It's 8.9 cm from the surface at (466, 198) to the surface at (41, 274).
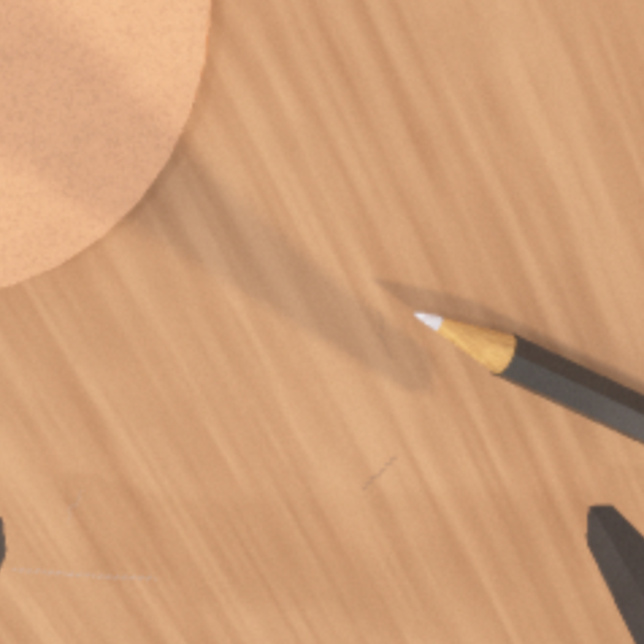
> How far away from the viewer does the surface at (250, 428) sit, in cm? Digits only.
21.1
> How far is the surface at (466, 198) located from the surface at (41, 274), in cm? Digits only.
8.9
